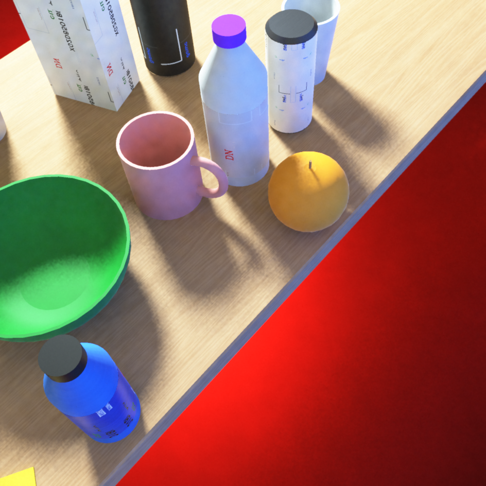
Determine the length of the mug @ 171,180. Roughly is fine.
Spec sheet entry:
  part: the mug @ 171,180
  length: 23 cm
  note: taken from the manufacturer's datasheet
23 cm
